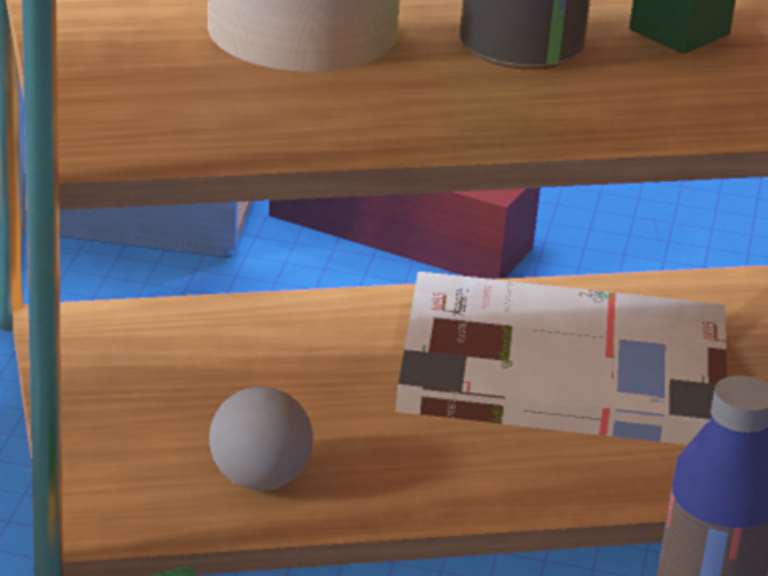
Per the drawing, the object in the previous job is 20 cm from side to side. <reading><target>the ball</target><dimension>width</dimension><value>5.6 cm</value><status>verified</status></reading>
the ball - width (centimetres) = 5.6
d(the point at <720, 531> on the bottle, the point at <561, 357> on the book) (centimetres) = 25
